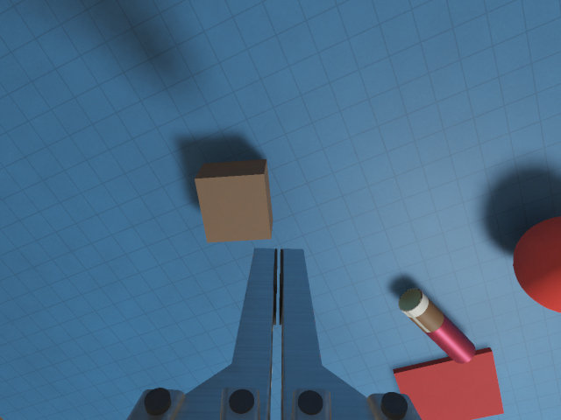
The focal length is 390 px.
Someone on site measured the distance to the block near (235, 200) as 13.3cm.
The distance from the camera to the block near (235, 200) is 13.3cm.
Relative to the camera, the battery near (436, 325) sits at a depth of 16cm.
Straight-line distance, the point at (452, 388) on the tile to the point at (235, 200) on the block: 14.3cm.
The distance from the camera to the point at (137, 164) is 14.3cm.
